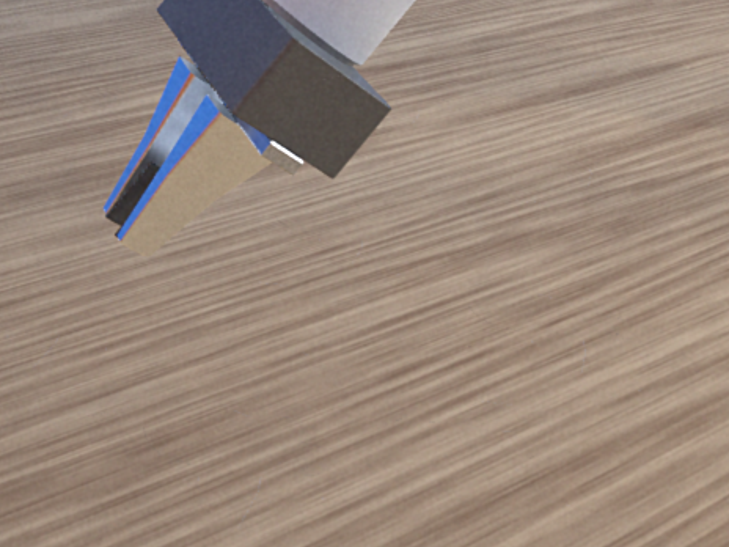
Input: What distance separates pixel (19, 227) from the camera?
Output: 99.2 cm
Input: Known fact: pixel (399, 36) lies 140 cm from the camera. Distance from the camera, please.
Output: 140 cm
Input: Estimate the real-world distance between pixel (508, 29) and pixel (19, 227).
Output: 61.6 cm
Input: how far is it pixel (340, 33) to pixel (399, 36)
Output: 93 cm
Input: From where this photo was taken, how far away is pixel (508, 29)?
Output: 141.5 cm
